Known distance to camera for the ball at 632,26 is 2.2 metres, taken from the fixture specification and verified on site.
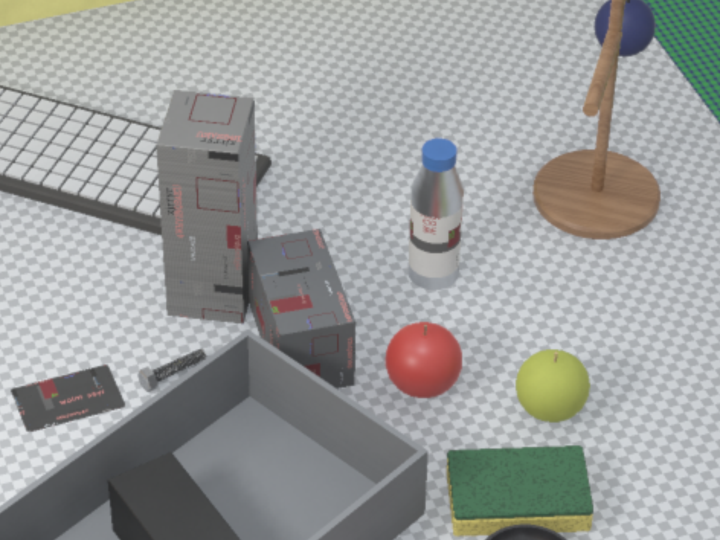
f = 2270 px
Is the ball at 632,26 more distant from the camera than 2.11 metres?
yes

